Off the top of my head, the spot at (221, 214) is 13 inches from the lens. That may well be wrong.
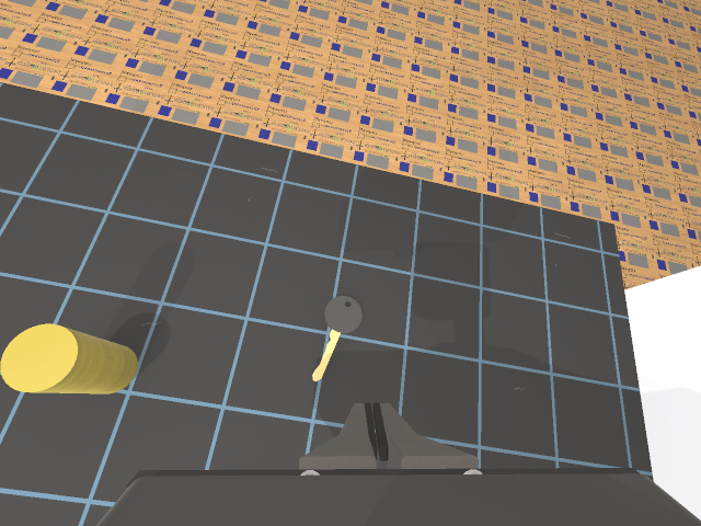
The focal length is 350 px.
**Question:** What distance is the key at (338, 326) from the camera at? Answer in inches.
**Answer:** roughly 9.2 inches

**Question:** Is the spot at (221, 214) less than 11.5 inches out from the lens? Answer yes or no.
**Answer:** yes

